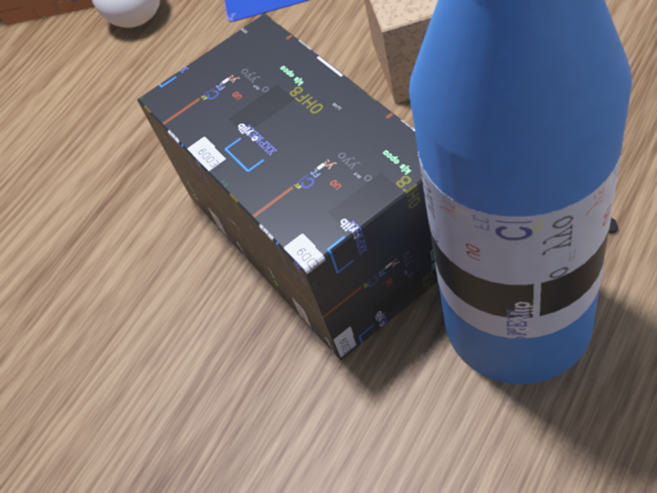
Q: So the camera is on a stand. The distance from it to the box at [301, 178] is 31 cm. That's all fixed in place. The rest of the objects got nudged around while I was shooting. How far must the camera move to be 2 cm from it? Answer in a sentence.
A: That would be 29 cm.
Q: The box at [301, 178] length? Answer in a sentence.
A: Along its longest axis, the box at [301, 178] measures 14.1 cm.
